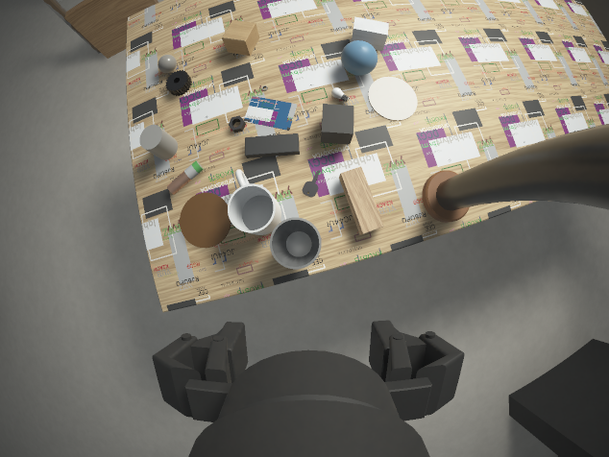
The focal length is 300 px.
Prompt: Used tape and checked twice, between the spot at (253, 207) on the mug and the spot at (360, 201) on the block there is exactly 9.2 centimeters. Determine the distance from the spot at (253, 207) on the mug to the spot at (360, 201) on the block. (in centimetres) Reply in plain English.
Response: It comes to 9.2 centimeters.

